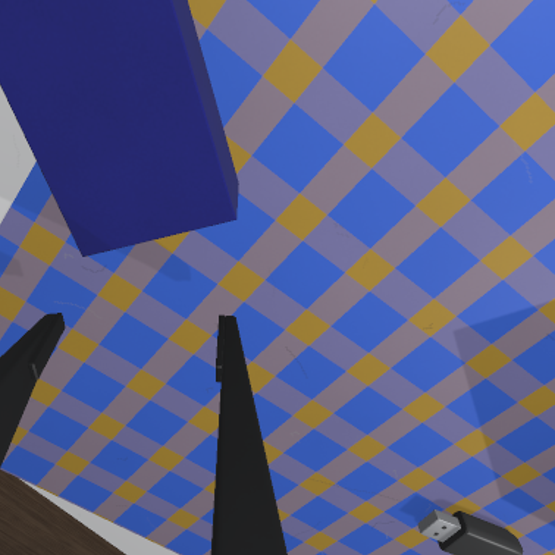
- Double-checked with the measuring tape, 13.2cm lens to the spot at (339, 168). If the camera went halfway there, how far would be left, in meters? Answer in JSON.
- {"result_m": 0.066}
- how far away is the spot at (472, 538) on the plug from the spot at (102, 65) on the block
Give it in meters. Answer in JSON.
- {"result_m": 0.222}
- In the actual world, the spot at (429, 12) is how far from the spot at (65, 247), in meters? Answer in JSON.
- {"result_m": 0.12}
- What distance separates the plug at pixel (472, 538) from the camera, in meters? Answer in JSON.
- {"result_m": 0.205}
